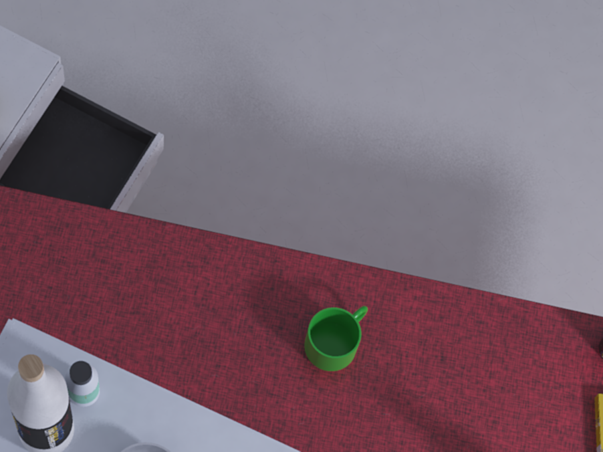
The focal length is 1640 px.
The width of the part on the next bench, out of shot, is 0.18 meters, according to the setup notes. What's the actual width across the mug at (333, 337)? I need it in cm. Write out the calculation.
Distance from the camera ≈ 276.8 cm
Edges: (308, 329), (359, 341)
Apparent span = √((359 − 308)² + (341 − 329)²) = 52 px
Actual span = distance from the camera × apparent span / focal length = 276.8 × 52 / 1640 = 8.8 cm
